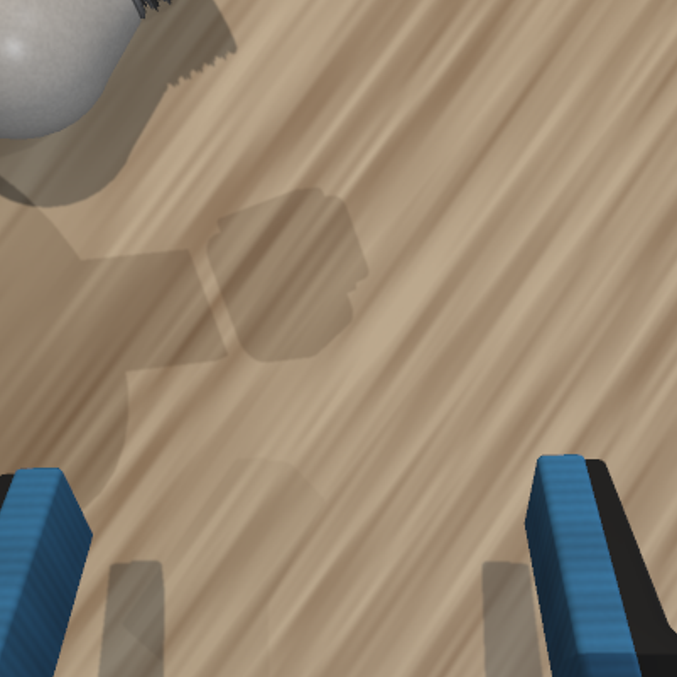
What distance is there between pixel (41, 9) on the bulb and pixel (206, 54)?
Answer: 4 cm
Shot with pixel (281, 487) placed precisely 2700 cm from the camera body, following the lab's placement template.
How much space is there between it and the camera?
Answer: About 15.6 cm, going by the photo. Is 2700 cm a typo?
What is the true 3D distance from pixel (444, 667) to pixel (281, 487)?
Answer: Approximately 5 cm.
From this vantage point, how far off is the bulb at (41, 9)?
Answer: I'd say 12.4 cm.
